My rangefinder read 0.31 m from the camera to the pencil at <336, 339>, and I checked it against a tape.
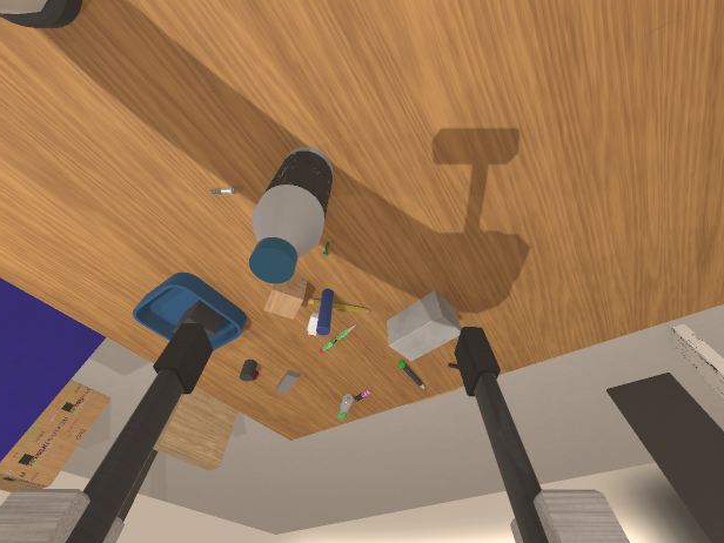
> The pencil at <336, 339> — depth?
0.31 m from the camera.
